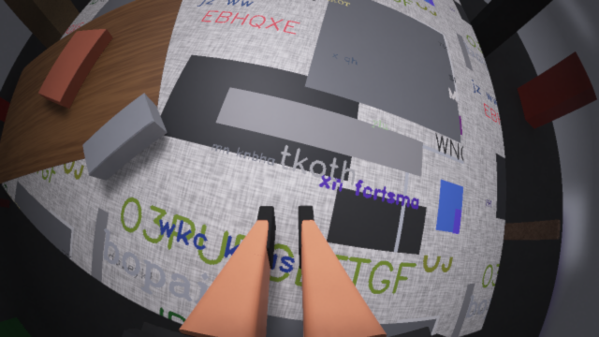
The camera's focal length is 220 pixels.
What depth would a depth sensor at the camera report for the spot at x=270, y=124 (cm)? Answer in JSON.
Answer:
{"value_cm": 17.5}
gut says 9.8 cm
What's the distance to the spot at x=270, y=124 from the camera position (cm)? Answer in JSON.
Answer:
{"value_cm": 17.5}
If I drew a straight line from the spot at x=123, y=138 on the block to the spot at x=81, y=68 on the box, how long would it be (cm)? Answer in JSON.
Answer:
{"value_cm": 16.2}
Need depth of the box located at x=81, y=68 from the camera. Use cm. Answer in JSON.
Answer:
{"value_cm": 14.6}
